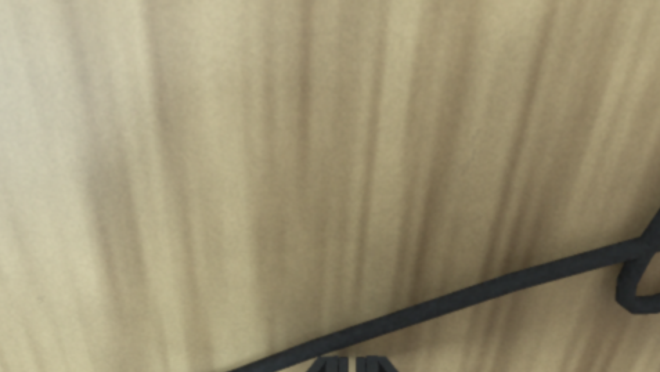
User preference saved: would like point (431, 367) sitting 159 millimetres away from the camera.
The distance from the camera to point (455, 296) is 106 millimetres.
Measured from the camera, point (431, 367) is 120 millimetres away.
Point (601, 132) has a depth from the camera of 90 millimetres.
